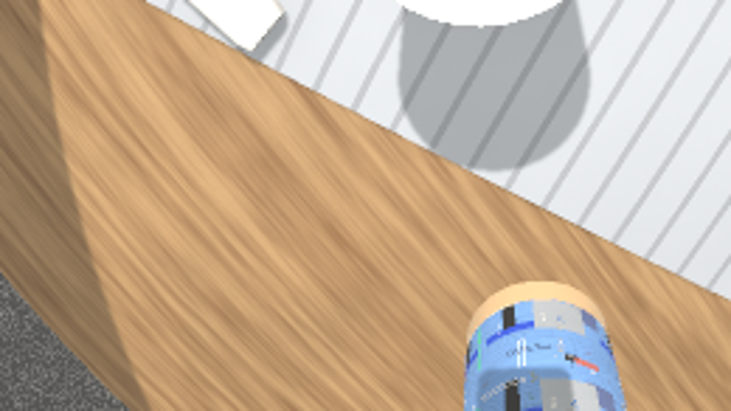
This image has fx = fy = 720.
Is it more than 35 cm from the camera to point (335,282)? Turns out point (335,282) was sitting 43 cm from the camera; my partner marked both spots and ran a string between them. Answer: Yes
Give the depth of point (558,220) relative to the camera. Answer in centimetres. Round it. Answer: 39 cm
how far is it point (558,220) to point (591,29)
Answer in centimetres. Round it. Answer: 11 cm
